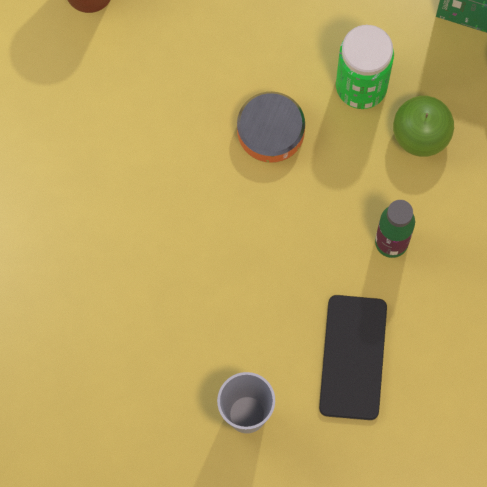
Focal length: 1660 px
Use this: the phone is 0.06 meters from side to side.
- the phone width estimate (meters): 0.06
